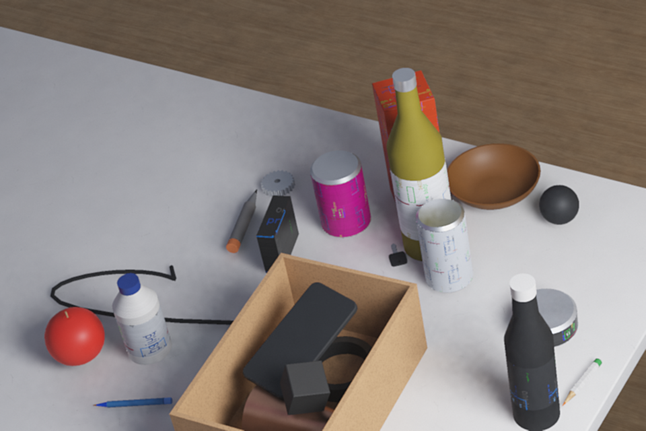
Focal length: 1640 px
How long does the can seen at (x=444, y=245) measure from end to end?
0.13 meters

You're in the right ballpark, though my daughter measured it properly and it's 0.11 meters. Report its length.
0.11 meters

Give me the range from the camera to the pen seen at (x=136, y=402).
1.83 meters

